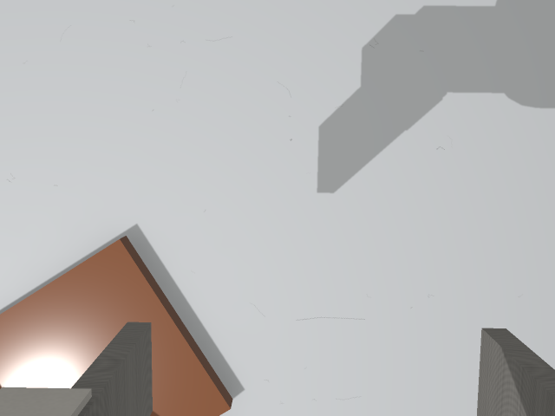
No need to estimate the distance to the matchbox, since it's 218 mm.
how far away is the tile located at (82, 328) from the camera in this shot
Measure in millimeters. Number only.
225
